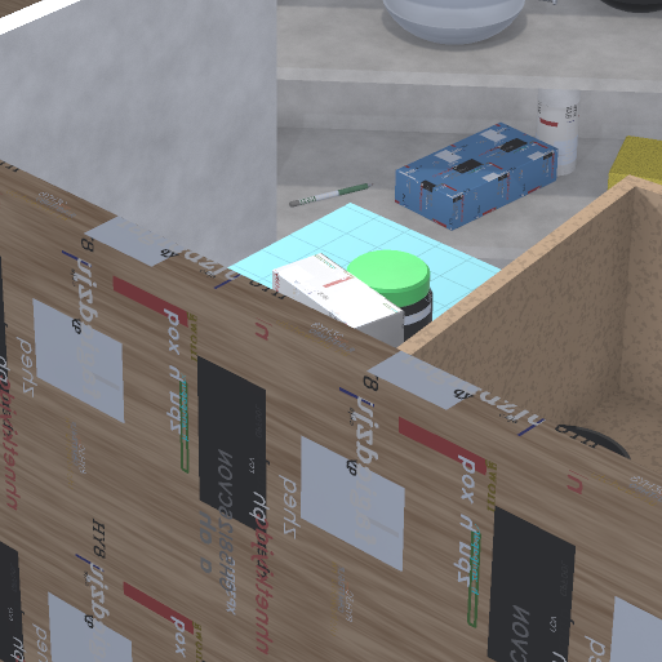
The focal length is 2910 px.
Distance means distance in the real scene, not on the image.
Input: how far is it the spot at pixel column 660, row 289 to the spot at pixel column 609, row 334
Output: Approximately 0.05m.
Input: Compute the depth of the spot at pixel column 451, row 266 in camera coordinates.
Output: Approximately 2.27m.
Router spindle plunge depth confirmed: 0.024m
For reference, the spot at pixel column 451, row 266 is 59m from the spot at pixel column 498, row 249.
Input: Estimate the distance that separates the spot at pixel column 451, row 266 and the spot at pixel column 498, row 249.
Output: Roughly 1.37m. The 59m figure must have the wrong number or unit.
